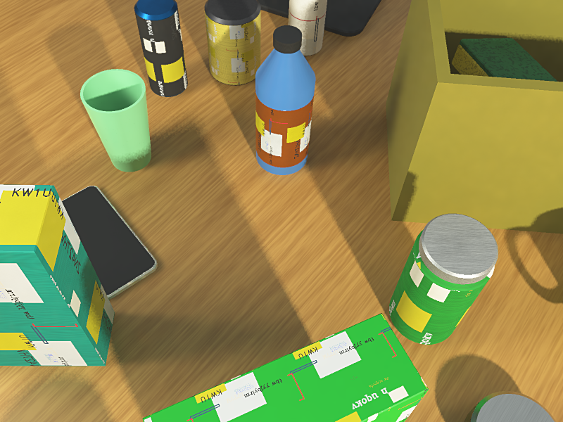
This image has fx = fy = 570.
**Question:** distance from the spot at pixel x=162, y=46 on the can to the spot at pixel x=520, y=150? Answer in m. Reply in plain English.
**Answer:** About 0.445 meters, straight-line.

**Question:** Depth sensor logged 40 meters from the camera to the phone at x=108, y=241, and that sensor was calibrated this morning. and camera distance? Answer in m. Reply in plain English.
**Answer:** 40 meters can't be right. It looks like about 0.651 meters.

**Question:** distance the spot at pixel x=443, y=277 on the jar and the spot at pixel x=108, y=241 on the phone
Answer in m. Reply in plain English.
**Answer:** Just about 0.373 meters.

